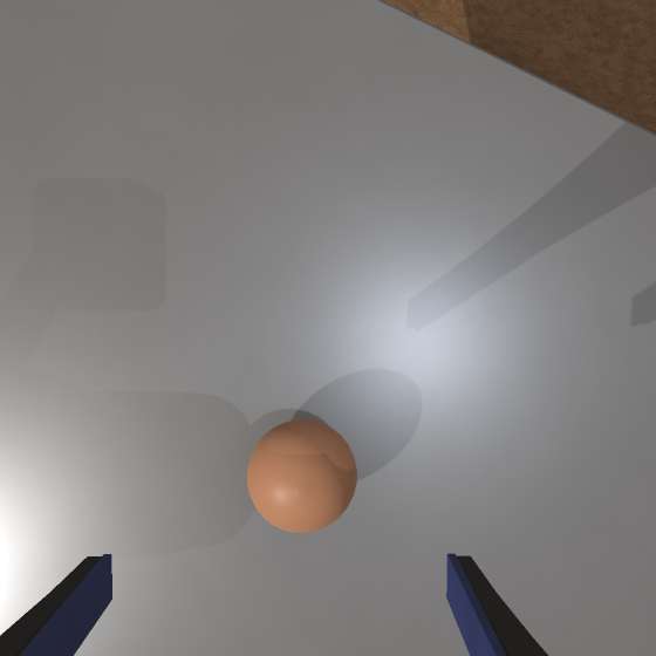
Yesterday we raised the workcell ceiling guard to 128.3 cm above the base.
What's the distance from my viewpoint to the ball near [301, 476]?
18.7 cm
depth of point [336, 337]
22.5 cm
